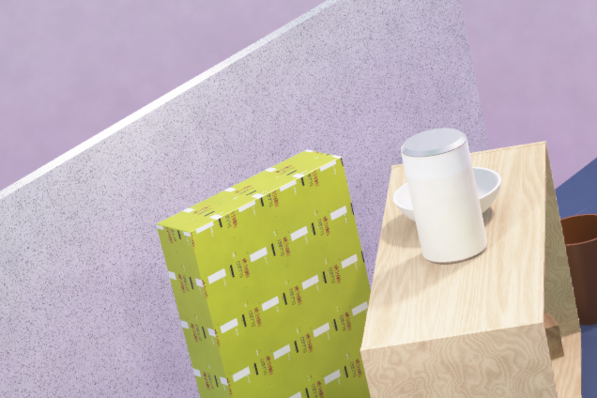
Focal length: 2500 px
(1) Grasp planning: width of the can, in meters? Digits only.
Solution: 0.06
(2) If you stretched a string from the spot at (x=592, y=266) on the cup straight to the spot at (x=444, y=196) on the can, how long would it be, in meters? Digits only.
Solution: 0.42
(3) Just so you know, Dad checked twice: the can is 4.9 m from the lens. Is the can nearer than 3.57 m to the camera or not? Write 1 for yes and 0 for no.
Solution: 0
